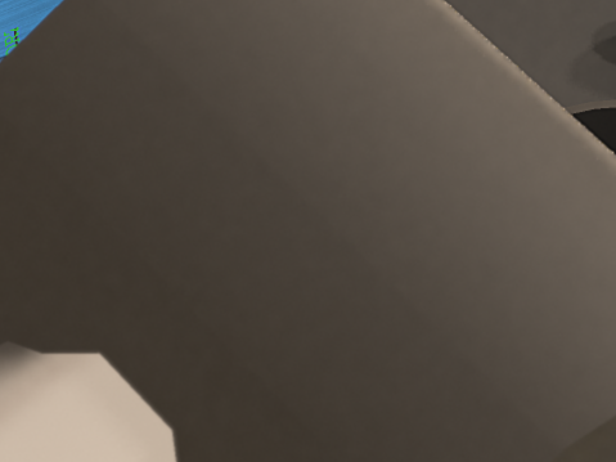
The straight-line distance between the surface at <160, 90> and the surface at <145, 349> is 4 cm.
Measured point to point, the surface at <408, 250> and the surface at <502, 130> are 3 cm apart.
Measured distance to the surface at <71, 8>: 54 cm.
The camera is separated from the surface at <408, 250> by 51 cm.
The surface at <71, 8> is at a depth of 54 cm.
